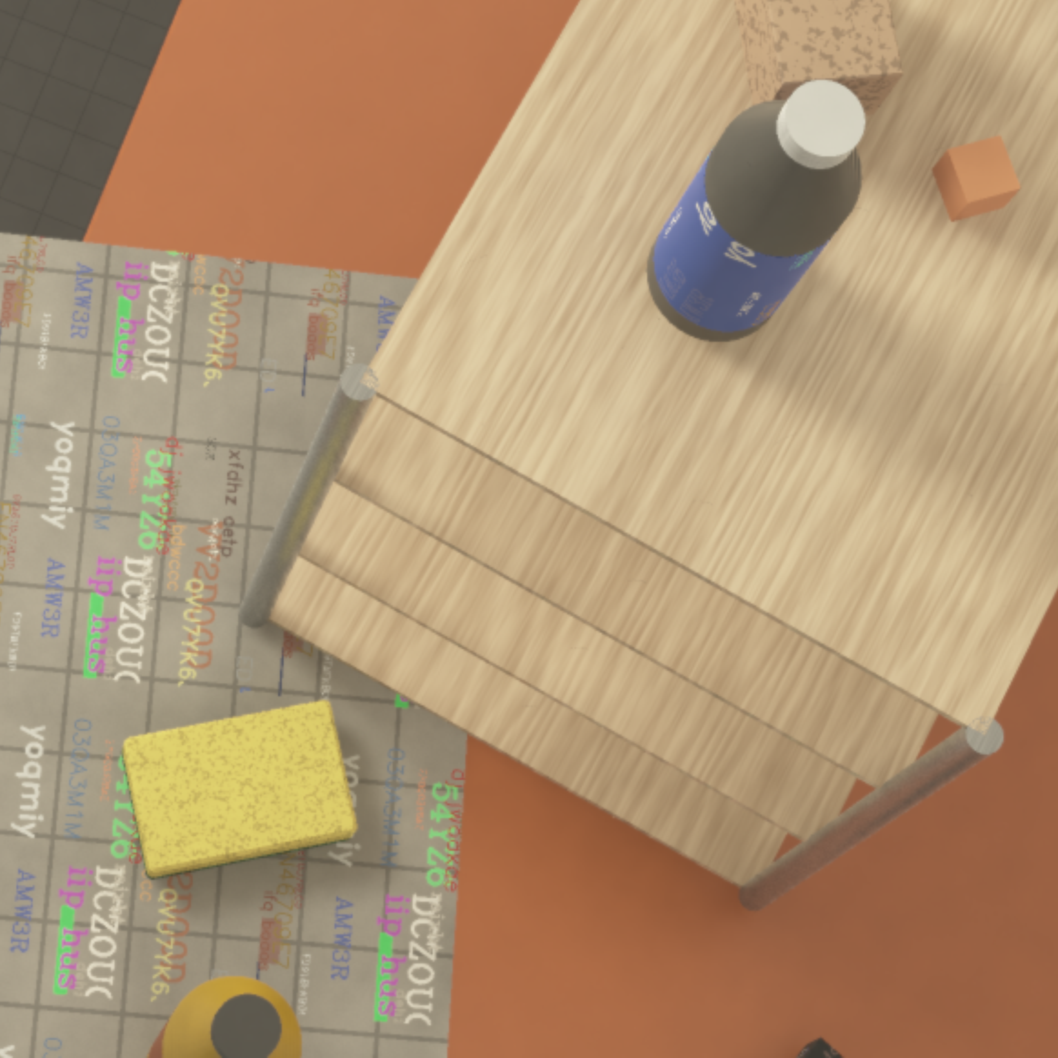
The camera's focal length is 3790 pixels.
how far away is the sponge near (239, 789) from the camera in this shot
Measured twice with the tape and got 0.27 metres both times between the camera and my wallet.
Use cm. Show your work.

True span ≈ 6.9 cm
Opposite edges: (225, 720), (253, 859)
Span in the image = sqrt((253 - 225)^2 + (859 - 720)^2) = 142 px
Distance from the camera = focal length * true span / span in the image = 3790 * 6.9 / 142 = 184.2 cm
